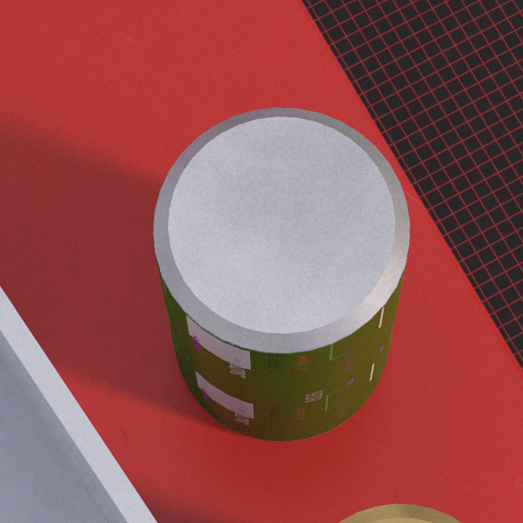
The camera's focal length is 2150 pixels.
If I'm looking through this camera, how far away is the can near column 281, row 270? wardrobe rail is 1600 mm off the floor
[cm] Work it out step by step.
Physical span ≈ 6.4 cm
Opposite edges: (155, 249), (398, 297)
Span in pixels = √((398 − 155)² + (297 − 249)²) = 248 px
Depth = focal length × physical span ÷ span in pixels = 2150 × 6.4 ÷ 248 = 55.5 cm
